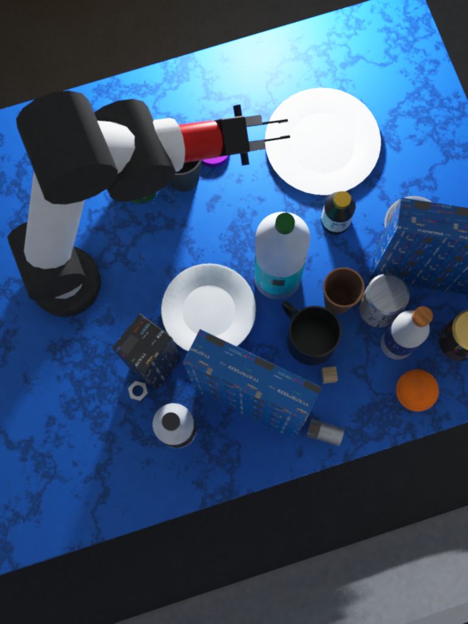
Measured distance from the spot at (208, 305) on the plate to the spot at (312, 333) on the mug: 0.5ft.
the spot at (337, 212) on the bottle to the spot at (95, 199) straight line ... 1.2ft
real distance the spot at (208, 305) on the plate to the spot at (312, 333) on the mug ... 0.5ft
